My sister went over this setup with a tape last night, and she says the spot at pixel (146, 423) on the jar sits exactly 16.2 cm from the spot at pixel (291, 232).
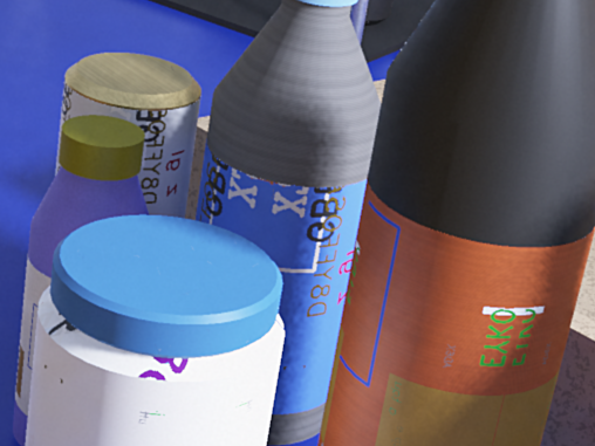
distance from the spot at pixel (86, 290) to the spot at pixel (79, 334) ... 1.8 cm.
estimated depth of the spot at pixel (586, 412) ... 72.6 cm.
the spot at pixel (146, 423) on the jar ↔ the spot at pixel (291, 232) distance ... 16.2 cm.
